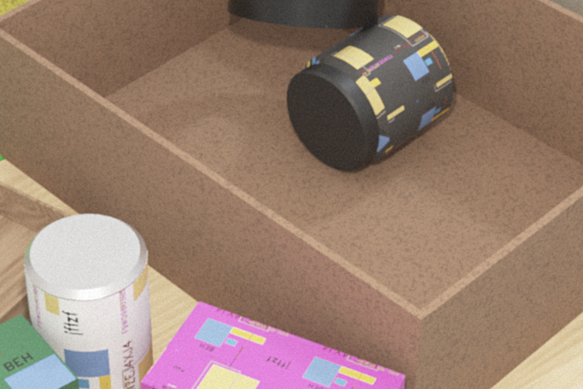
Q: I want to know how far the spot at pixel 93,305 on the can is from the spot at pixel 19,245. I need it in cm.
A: 19.5 cm
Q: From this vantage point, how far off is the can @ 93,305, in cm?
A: 94.8 cm
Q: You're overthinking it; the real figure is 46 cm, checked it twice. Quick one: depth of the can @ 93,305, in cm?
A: 46 cm
